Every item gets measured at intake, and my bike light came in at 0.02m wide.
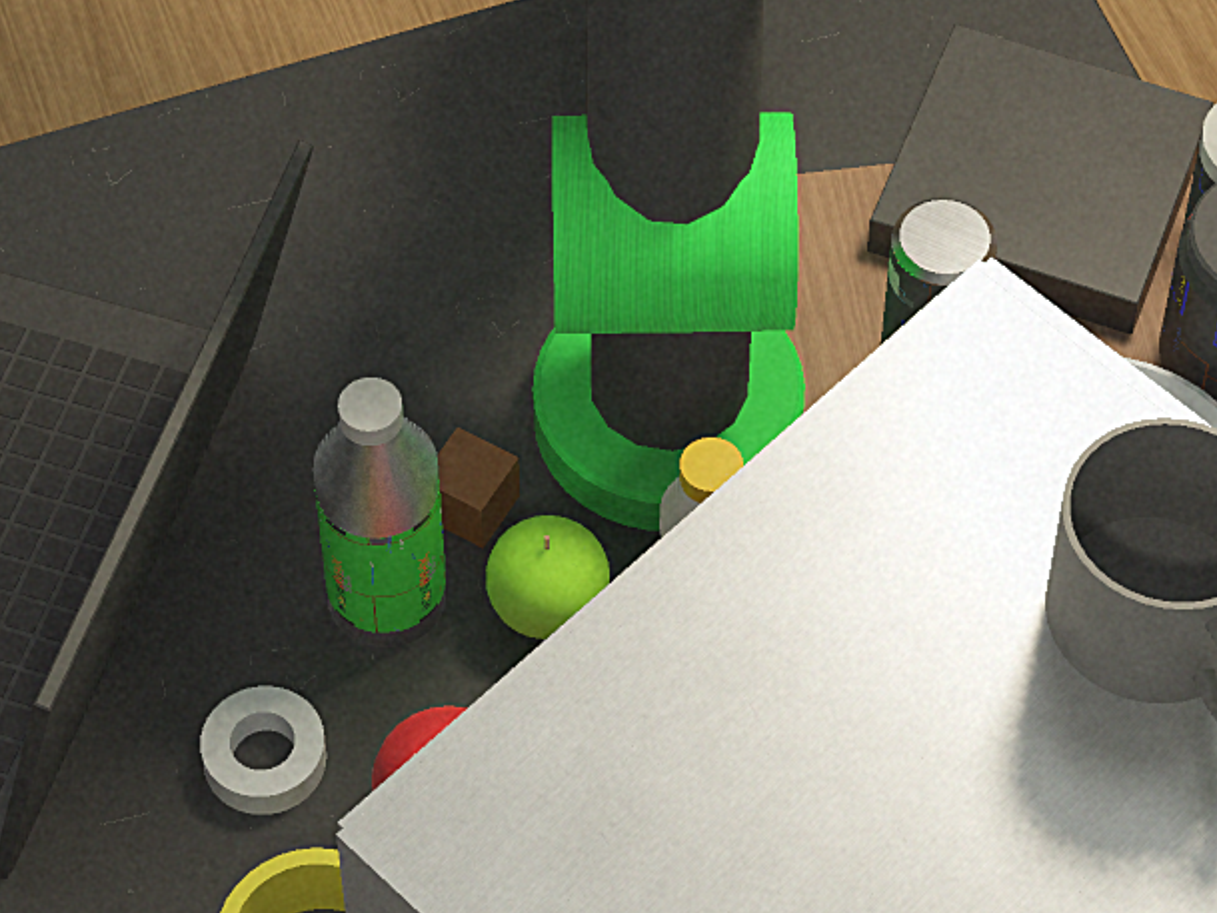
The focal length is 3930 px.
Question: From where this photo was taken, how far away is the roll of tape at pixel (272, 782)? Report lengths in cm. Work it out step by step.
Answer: True size ≈ 5.9 cm
Endpoints: (202, 751), (324, 751)
Size in the image = 324 - 202 = 122 px
Distance = focal length · true size / size in the image = 3930 · 5.9 / 122 = 190.1 cm
